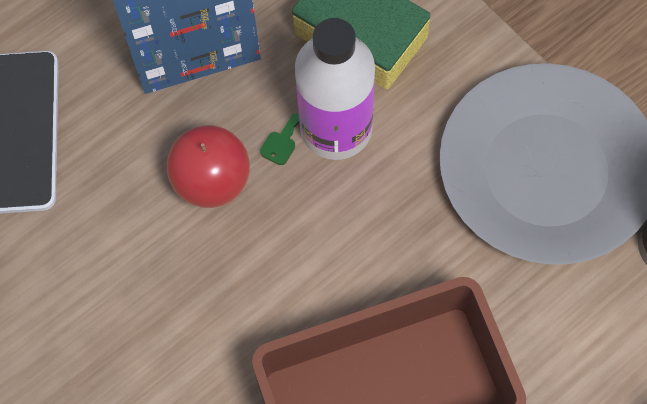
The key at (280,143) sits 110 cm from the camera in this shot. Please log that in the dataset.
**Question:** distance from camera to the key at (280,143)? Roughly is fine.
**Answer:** 110 cm

